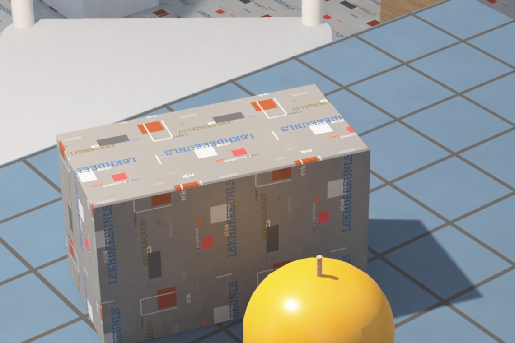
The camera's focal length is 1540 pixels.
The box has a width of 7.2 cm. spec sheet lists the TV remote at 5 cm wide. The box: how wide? From what you told me, 7.2 cm.
